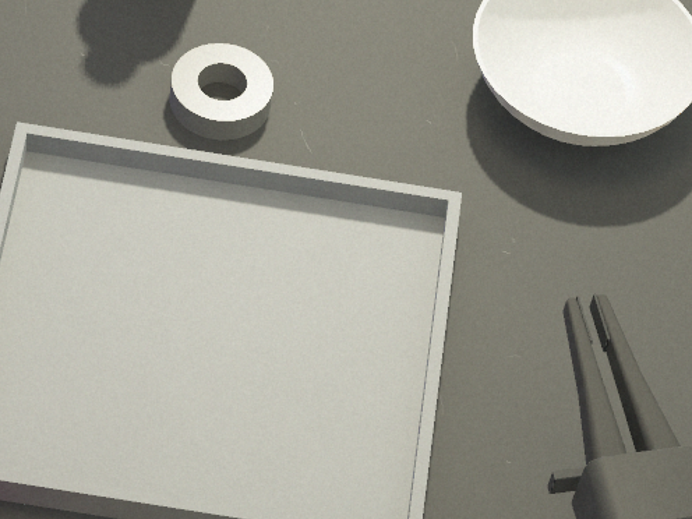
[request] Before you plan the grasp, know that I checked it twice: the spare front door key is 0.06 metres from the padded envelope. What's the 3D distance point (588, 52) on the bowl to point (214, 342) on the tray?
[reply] 0.35 metres
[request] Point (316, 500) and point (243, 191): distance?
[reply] 0.23 metres
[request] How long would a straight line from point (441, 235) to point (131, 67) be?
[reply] 0.24 metres
